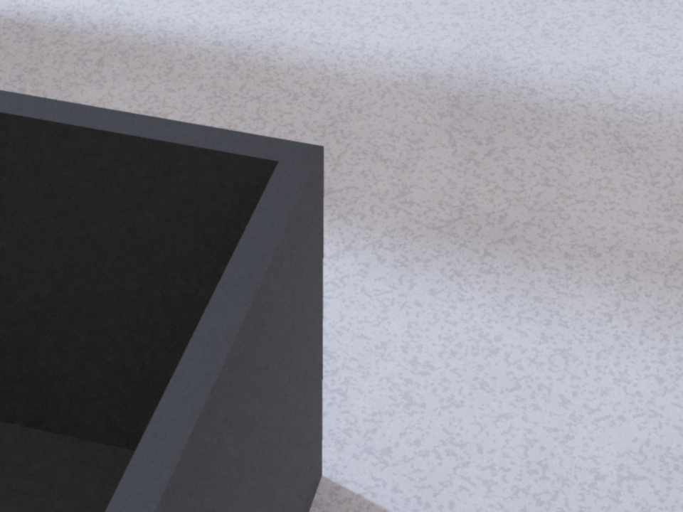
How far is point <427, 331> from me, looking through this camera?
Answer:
45.7 cm.
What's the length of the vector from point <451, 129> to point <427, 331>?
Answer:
11 cm.
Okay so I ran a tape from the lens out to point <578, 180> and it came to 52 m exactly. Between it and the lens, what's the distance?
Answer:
52 m can't be right. It looks like about 51.7 cm.
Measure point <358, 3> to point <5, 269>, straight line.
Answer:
27.3 cm.
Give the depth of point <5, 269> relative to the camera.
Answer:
37.7 cm.
